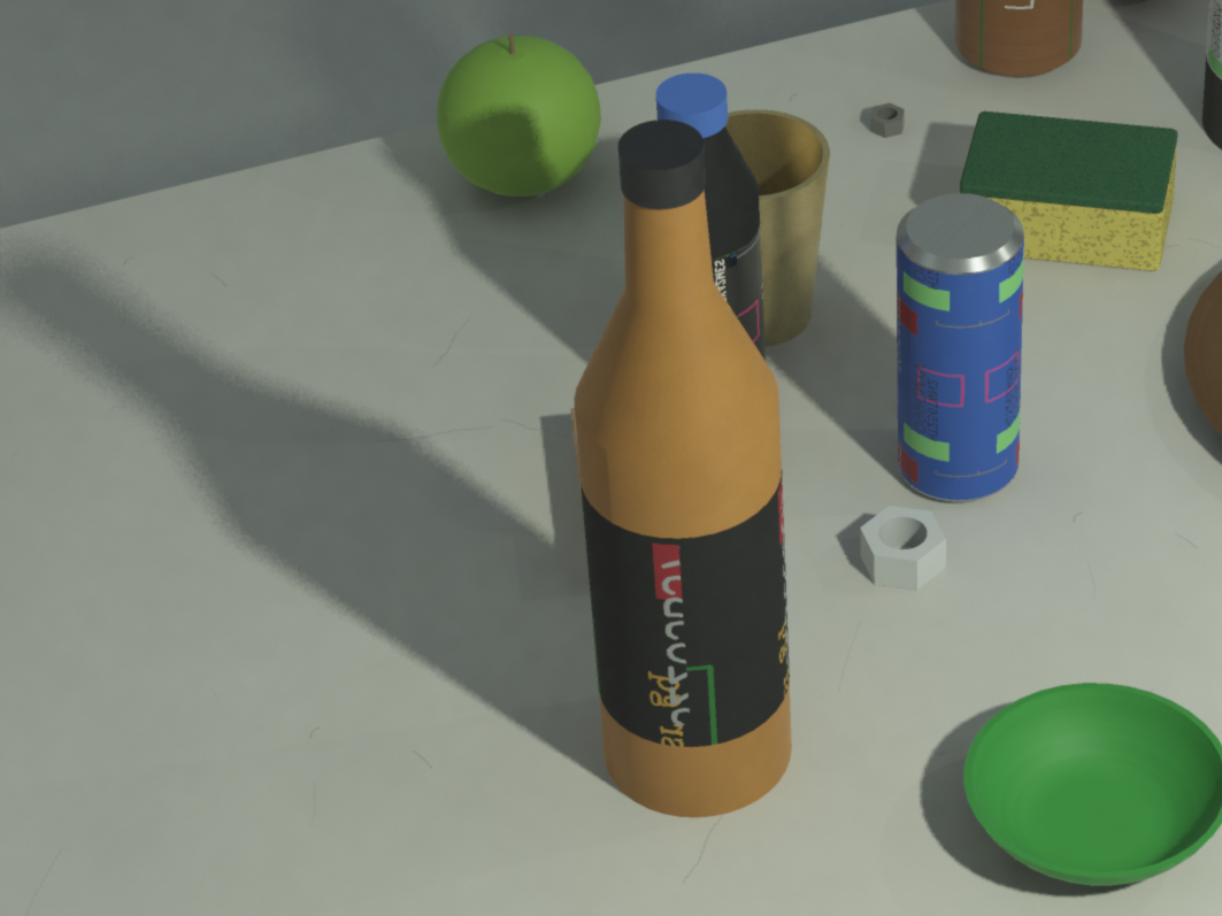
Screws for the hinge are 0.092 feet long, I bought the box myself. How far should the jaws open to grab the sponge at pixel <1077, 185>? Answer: 0.2 feet.
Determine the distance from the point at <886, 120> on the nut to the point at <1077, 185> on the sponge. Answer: 0.4 feet.
